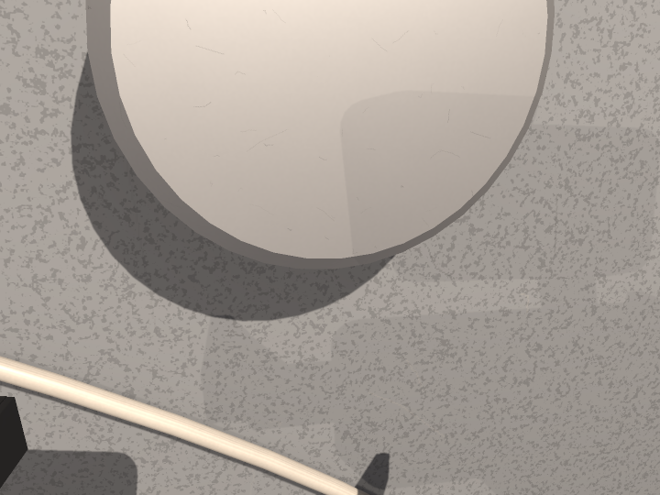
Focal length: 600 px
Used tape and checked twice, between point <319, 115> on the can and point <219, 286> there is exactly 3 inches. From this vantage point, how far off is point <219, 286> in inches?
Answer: 7.3 inches
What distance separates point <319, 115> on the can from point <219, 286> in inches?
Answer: 3 inches
